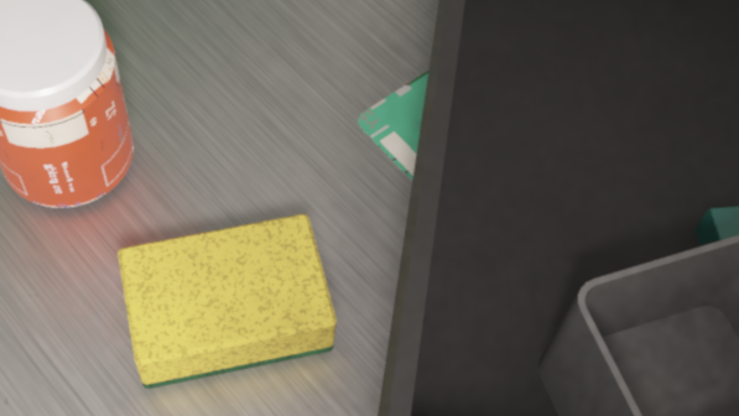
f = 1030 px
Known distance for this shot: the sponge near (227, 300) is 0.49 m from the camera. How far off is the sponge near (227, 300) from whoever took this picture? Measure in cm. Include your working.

Distance from the camera = 49.0 cm (as stated)
Answer: 49.0 cm
